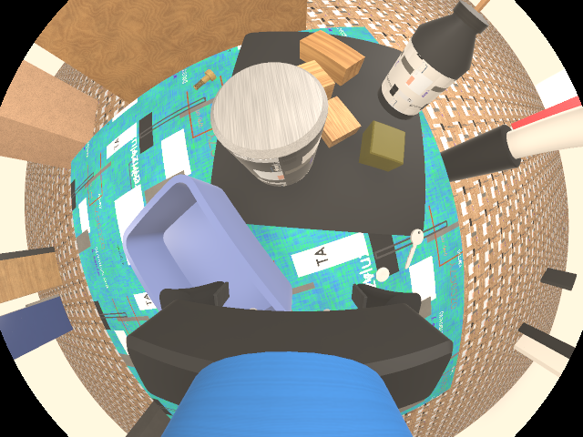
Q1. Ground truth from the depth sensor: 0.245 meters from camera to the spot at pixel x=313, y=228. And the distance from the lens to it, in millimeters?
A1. 245

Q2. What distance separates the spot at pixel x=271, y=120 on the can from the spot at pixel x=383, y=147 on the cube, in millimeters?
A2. 145

